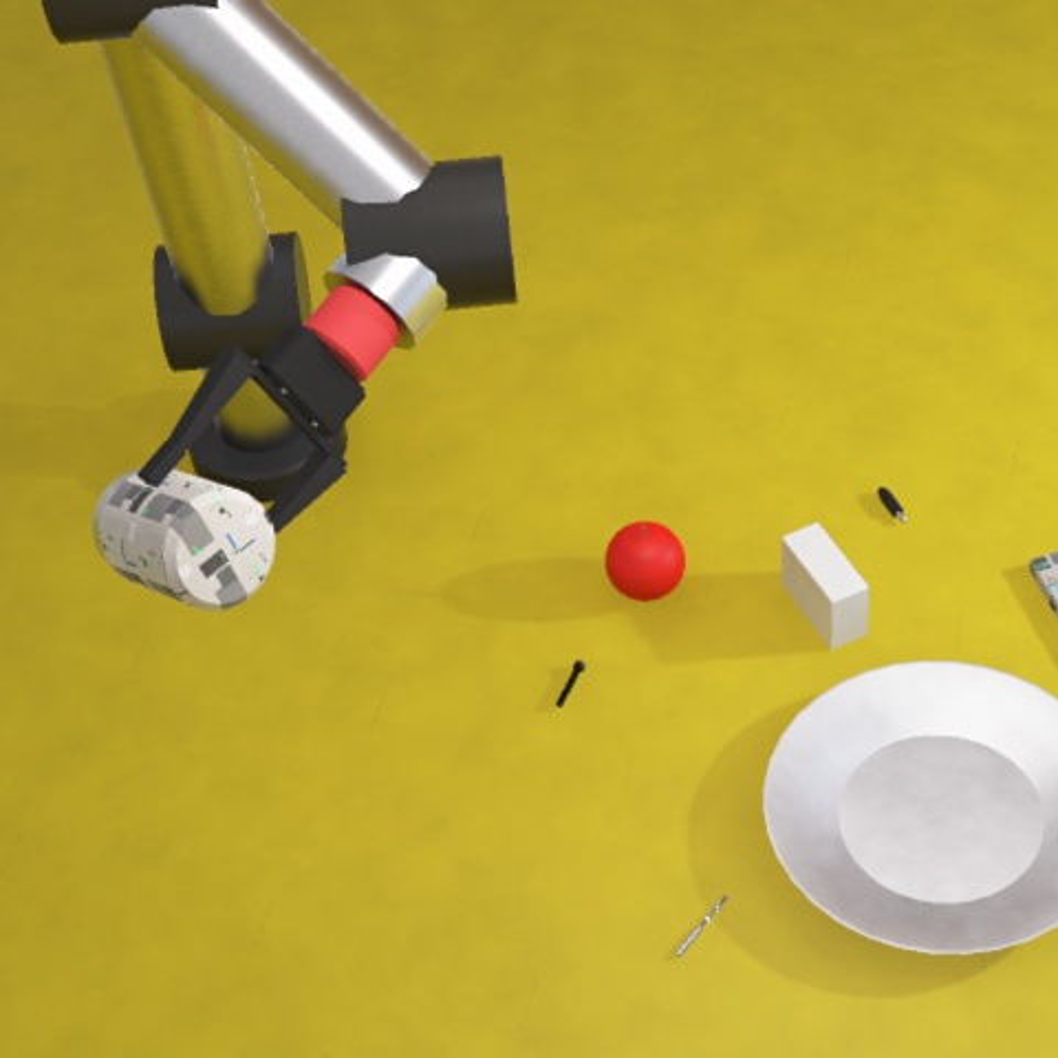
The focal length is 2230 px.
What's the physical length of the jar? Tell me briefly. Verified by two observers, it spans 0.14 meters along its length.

It's 0.14 meters long.

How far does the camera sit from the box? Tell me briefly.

Depth: 1.96 meters.

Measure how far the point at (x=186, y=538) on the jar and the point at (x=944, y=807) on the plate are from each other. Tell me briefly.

It comes to 0.67 meters.

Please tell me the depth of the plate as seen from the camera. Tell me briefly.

The depth is 1.87 meters.

